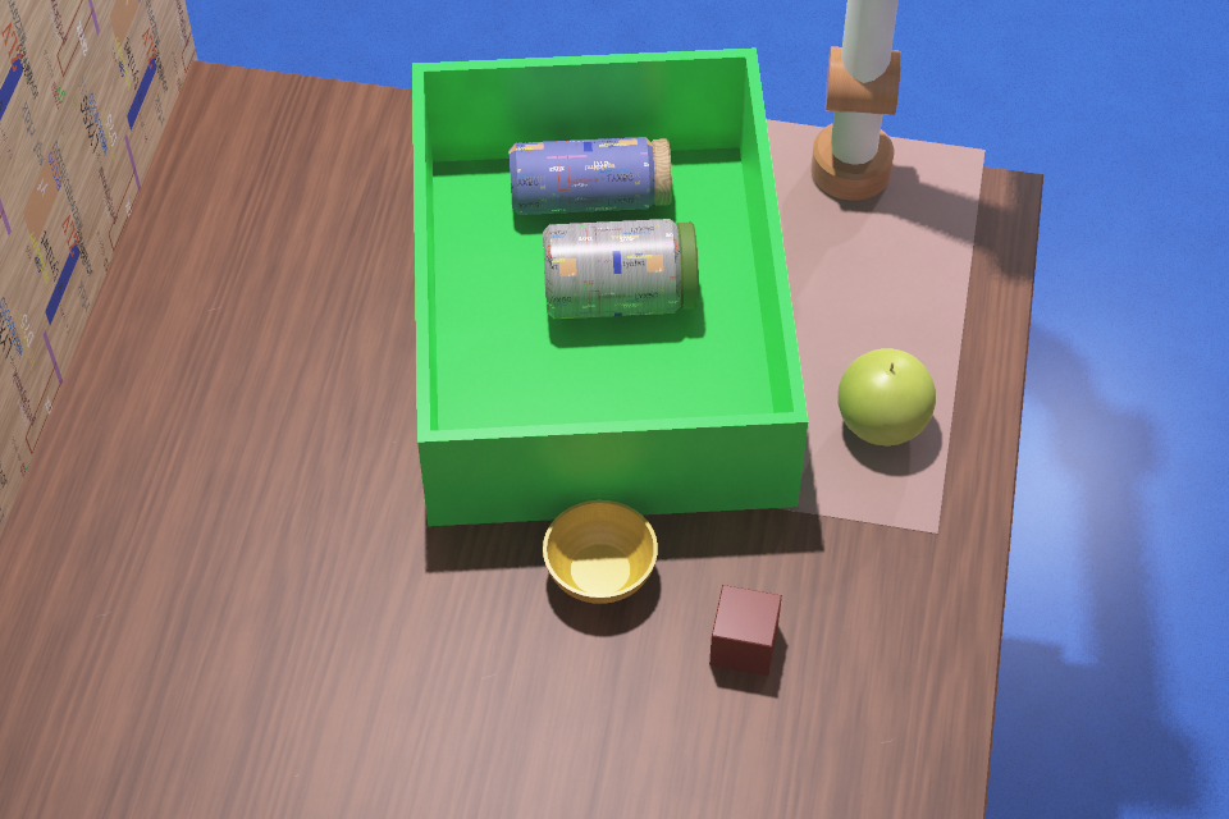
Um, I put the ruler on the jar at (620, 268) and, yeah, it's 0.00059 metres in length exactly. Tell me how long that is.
I think there's been a mix-up: it looks like 0.13 metres, not 0.00059 metres.
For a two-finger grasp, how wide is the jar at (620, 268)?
About 0.08 metres across.
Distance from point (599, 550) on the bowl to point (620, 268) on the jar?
I get 0.24 metres.
